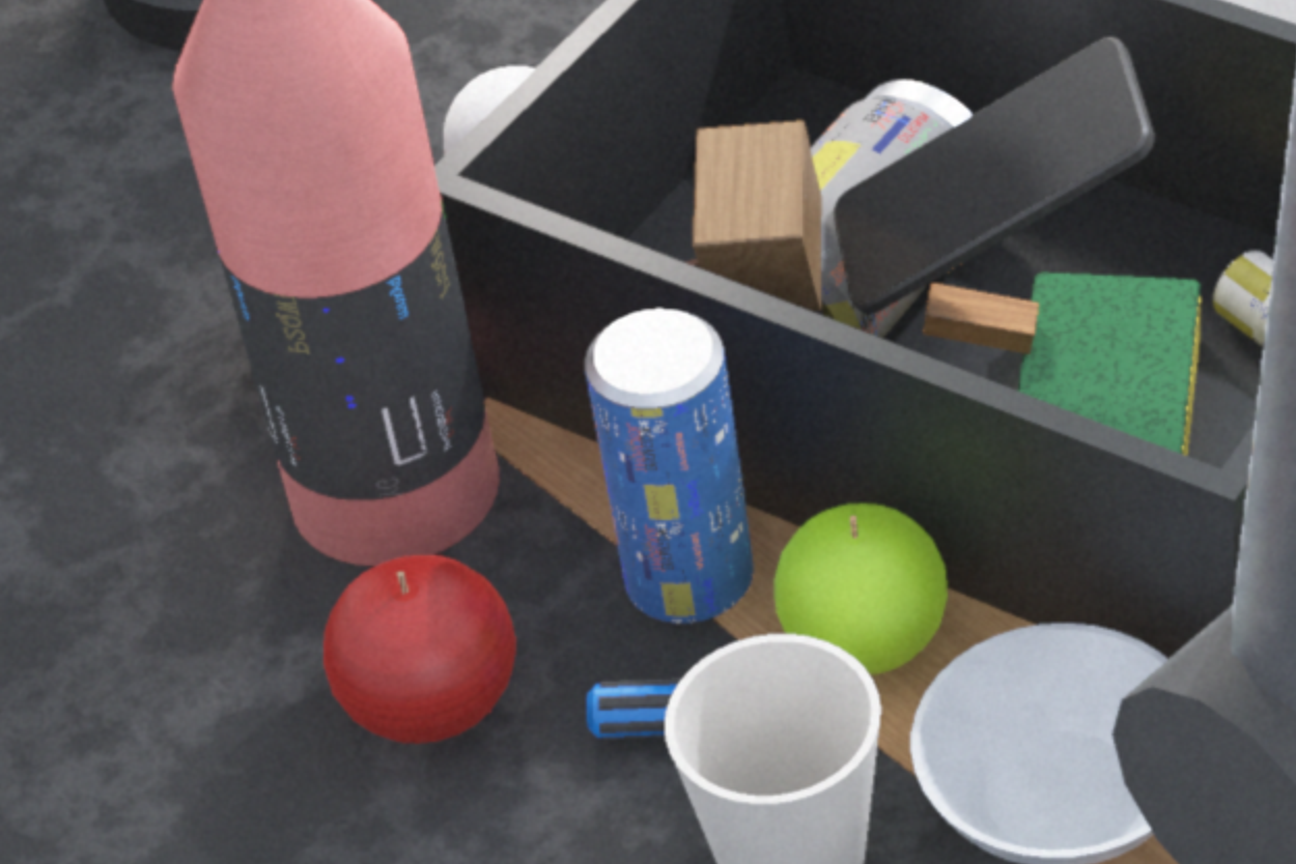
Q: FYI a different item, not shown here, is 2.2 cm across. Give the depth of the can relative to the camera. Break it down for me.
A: Actual size: about 5.1 cm
Edges: (605, 478), (736, 456)
Size in pixels = sqrt((736 - 605)^2 + (478 - 456)^2) = 133 px
Focal length: about 3300 px
Depth = focal length * actual size / size in pixels = 3300 * 5.1 / 133 = 126.5 cm
